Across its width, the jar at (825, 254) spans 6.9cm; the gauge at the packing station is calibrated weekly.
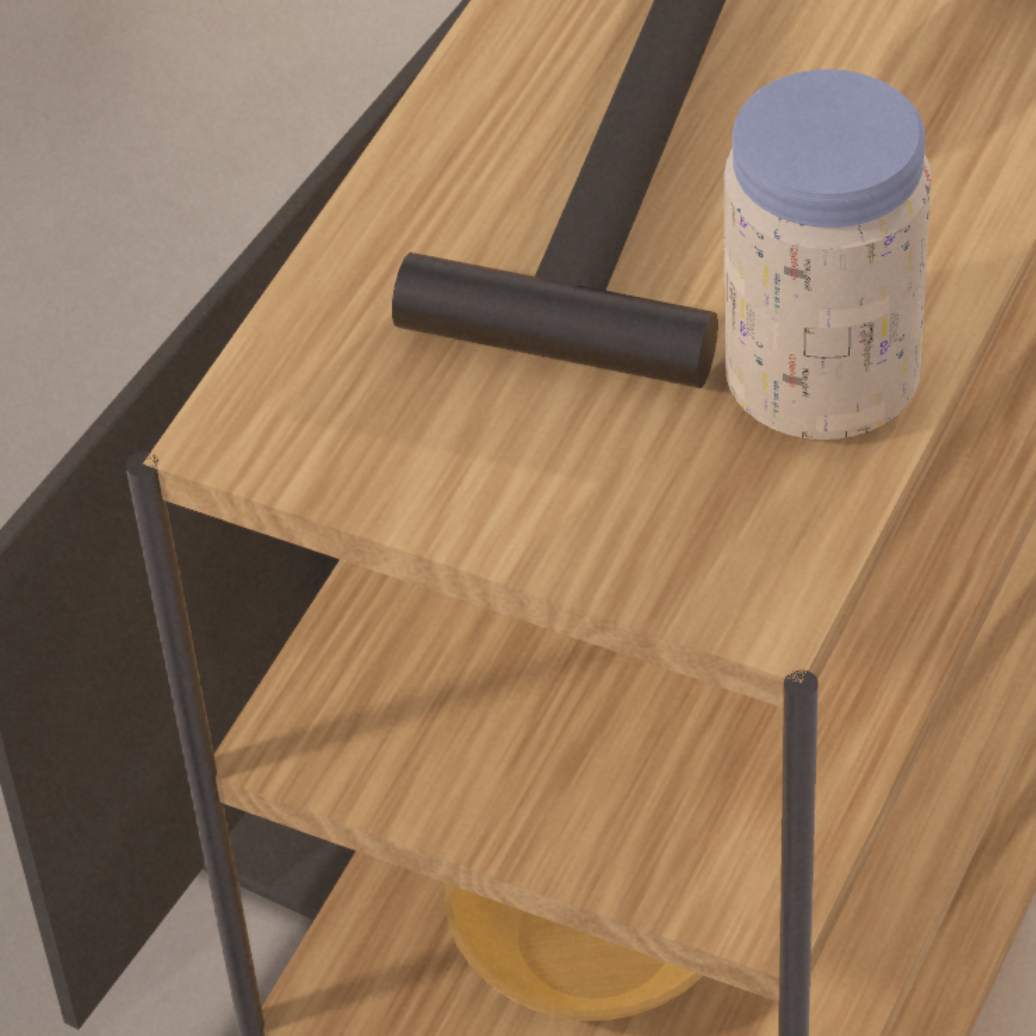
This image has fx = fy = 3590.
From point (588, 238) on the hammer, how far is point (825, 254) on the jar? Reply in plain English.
Straight line: 13.8cm.

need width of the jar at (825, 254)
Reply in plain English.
6.9cm

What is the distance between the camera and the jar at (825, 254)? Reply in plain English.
The camera is 121.3cm from the jar at (825, 254).

